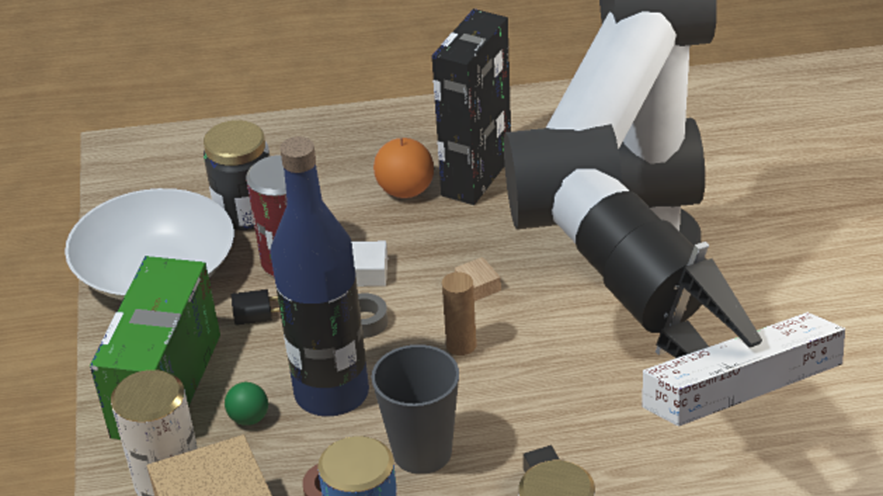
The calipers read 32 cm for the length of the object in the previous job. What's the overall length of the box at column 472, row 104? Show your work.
Distance from the camera ≈ 187.6 cm
Opposite edges: (469, 13), (475, 204)
Size in pixels = √((475 − 469)² + (204 − 13)²) = 191 px
Focal length ≈ 1700 px
Real size = distance from the camera × size in pixels / focal length = 187.6 × 191 / 1700 = 21.1 cm
